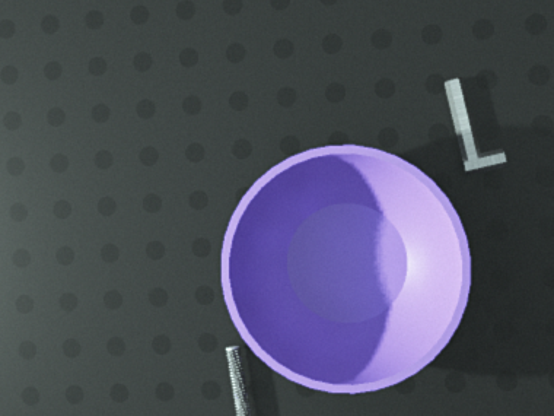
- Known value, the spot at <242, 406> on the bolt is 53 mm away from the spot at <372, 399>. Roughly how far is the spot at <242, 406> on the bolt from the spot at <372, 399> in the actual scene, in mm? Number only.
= 53
